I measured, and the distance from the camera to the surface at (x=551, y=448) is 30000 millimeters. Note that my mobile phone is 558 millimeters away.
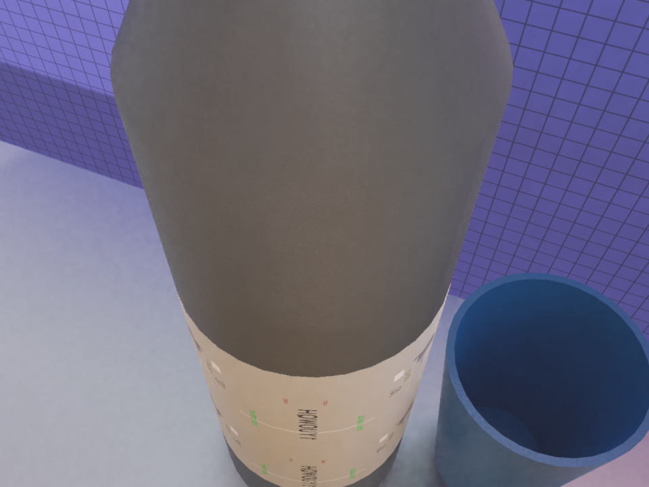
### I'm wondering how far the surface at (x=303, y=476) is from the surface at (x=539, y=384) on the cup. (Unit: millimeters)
122 millimeters

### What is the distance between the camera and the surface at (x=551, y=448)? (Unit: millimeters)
About 316 millimeters, going by the photo. Is 30000 millimeters a typo?

